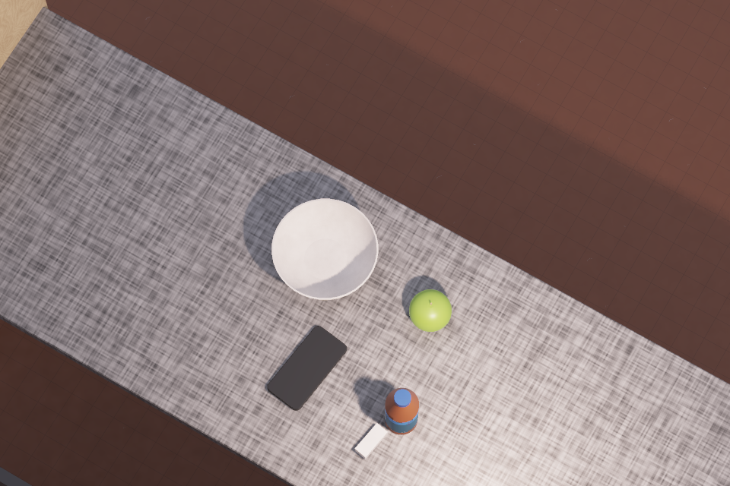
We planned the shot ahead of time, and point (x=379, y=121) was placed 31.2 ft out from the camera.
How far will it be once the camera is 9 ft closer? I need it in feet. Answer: 22.2
